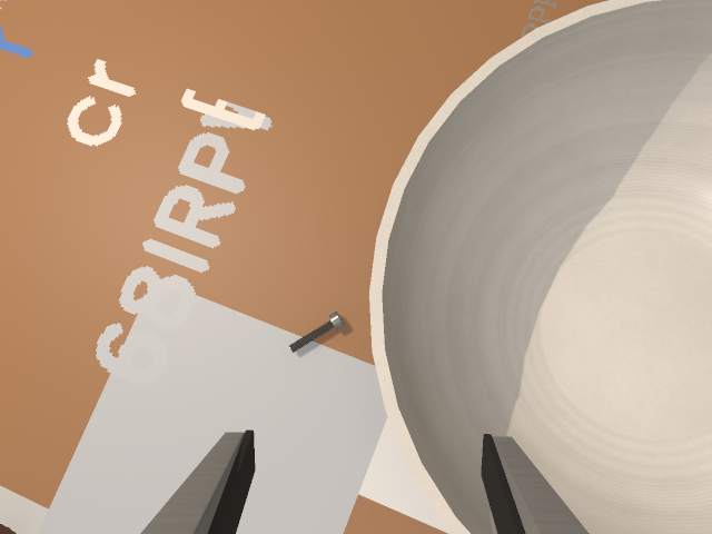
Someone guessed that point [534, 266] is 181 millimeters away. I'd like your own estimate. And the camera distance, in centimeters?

20.9

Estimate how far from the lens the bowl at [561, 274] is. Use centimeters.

20.9

